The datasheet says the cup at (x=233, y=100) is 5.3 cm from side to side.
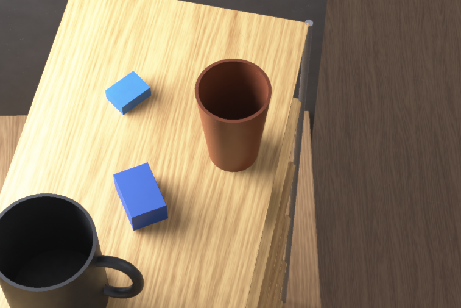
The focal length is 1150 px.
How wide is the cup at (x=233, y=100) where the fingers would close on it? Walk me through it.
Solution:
Real span ≈ 5.3 cm (from the question)
Answer: 5.3 cm
